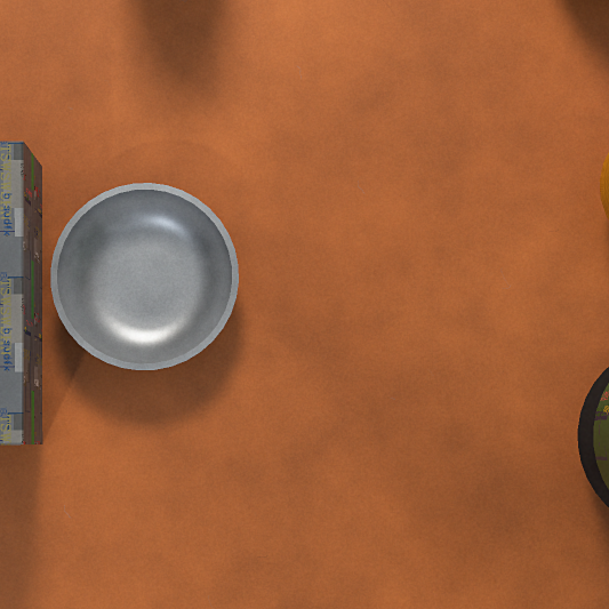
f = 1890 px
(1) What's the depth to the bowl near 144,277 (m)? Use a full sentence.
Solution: Relative to the camera, the bowl near 144,277 sits at a depth of 0.874 m.
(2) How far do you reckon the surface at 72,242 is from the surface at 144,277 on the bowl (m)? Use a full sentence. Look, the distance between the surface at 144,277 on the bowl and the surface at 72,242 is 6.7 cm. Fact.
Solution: The segment joining the surface at 144,277 on the bowl and the surface at 72,242 has a length of 0.067 m.
